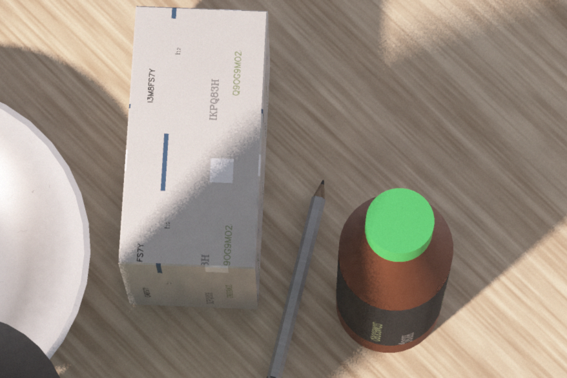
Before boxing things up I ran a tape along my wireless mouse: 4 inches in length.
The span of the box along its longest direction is 5.7 inches.
